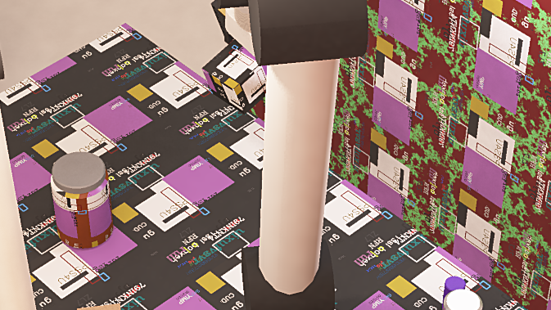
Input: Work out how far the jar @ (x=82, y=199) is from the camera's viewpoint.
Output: Roughly 2.35 m.
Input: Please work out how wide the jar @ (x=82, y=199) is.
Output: Roughly 0.08 m.
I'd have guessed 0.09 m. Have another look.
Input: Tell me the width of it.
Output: Roughly 0.08 m.
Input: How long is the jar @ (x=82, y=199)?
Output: Roughly 0.15 m.
